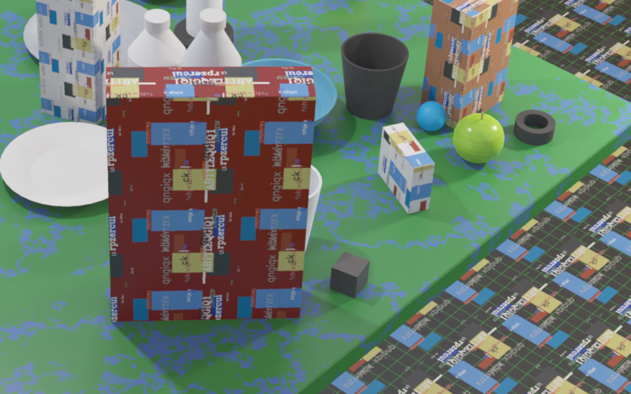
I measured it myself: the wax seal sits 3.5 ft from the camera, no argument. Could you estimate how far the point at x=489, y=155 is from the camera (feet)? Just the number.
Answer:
6.6
